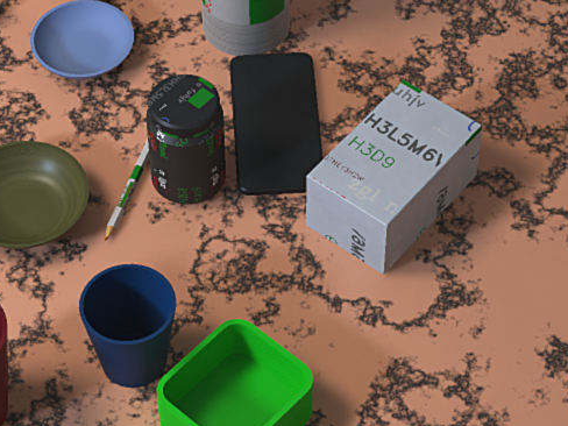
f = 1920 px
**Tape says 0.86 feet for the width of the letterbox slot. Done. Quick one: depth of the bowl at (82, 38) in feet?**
5 feet

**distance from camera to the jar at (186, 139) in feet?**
5 feet

